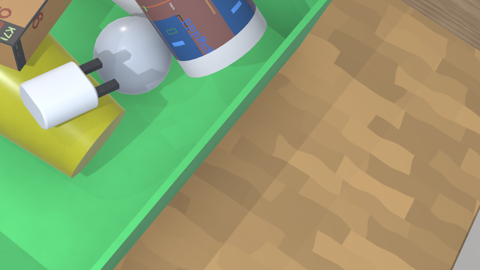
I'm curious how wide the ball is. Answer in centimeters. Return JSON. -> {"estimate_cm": 5.2}
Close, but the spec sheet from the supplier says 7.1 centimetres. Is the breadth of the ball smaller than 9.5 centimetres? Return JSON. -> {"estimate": true}
